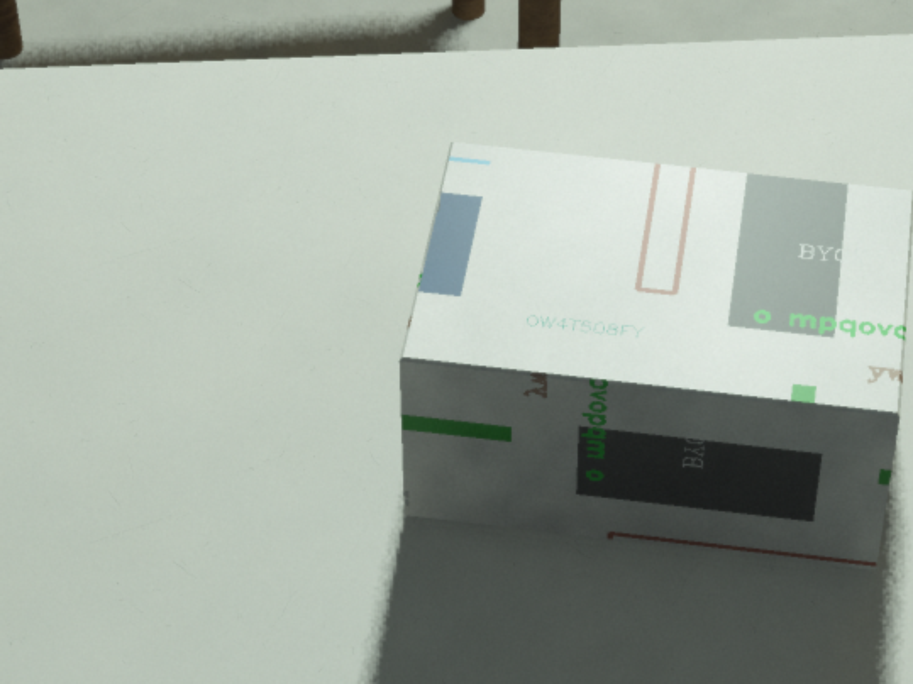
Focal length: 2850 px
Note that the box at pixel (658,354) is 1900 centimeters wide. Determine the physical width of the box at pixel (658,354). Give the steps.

1900 centimeters can't be right, so I'll go by the picture.
Depth ≈ 68.3 cm
Opposite edges: (409, 323), (902, 381)
Apparent span = √((902 - 409)² + (381 - 323)²) = 496 px
Physical span = depth × apparent span / focal length = 68.3 × 496 / 2850 = 11.9 cm
